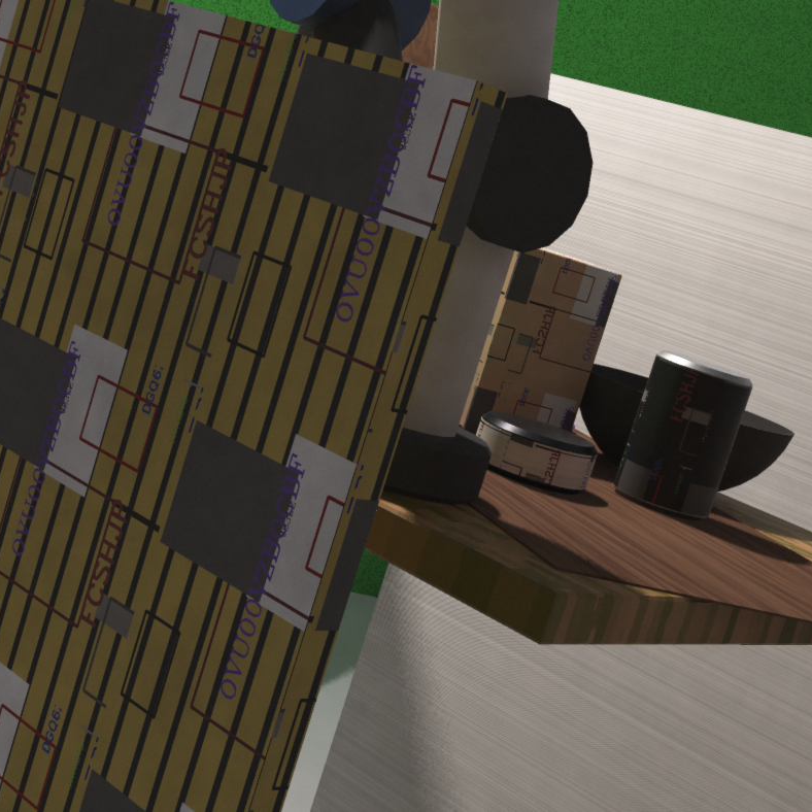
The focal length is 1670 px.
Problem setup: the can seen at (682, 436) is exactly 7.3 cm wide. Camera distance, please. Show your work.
True size ~ 7.3 cm (given)
Edges: (635, 421), (730, 452)
Size in the image = sqrt((730 - 635)**2 + (452 - 421)**2) = 100 px
Depth = focal length * true size / size in the image = 1670 * 7.3 / 100 = 121.9 cm
